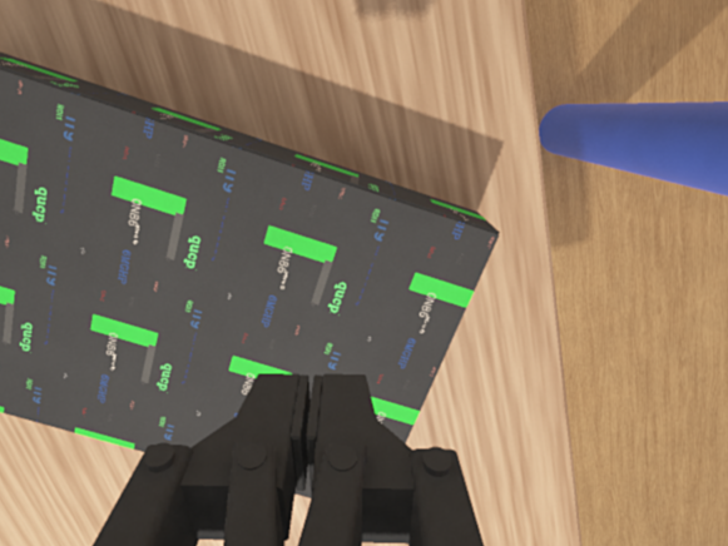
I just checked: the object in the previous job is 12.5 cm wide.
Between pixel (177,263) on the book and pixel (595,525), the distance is 137.3 cm.
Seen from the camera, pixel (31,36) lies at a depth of 17.5 cm.
